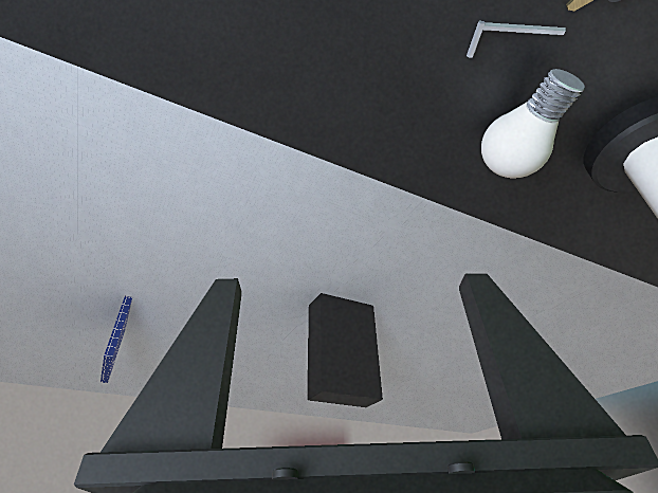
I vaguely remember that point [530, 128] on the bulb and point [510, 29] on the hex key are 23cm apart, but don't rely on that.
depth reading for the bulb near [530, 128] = 27.3cm
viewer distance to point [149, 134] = 141.2cm
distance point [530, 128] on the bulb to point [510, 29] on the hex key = 6.7cm
